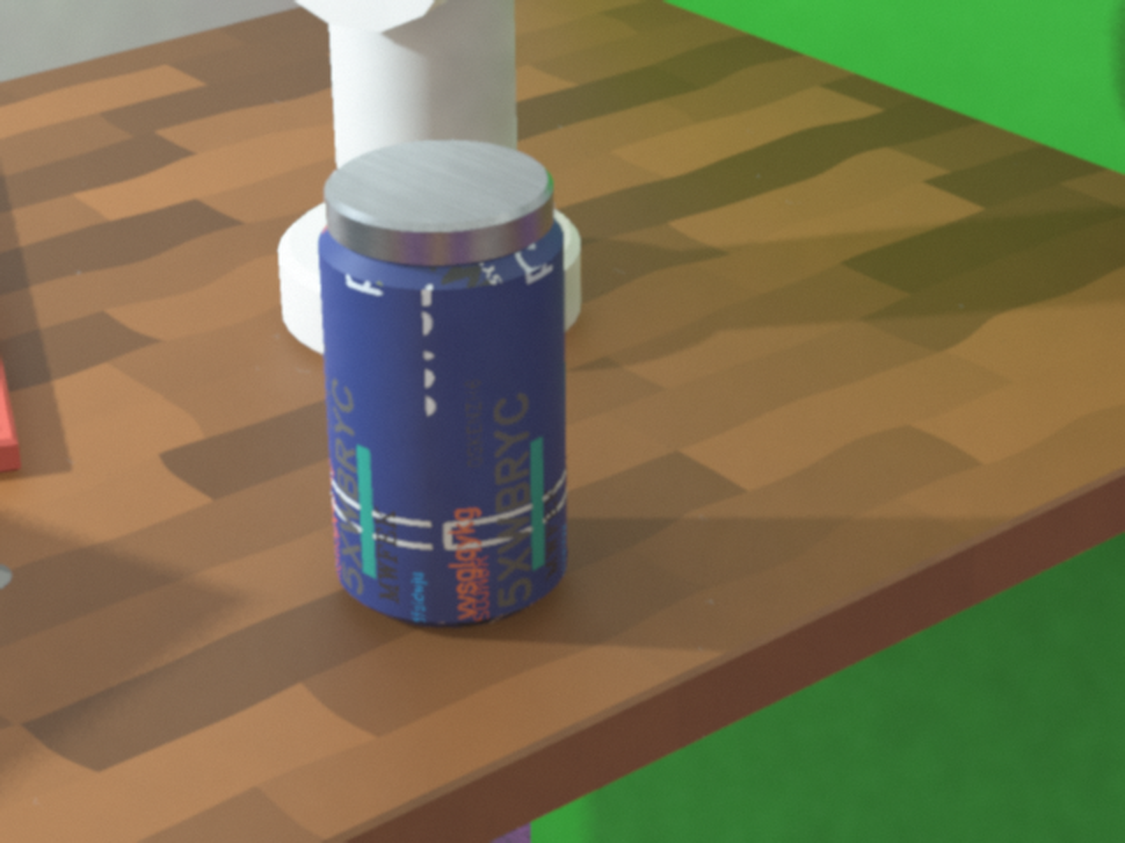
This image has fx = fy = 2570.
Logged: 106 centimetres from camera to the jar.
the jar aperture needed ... 10 centimetres.
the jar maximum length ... 21 centimetres.
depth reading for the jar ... 106 centimetres.
